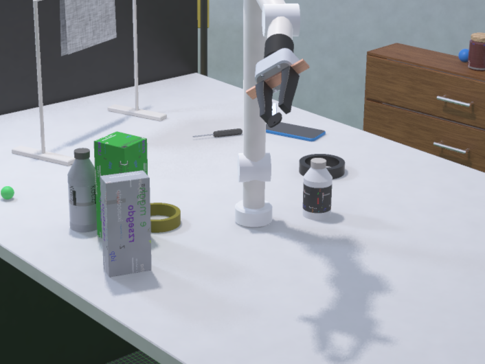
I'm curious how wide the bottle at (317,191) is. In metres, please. The span of the bottle at (317,191) from edge to edge is 0.06 metres.
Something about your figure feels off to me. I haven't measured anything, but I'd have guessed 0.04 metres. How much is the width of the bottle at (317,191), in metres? The bottle at (317,191) has a width of 0.06 metres.
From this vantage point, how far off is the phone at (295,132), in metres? The phone at (295,132) has a depth from the camera of 2.7 metres.
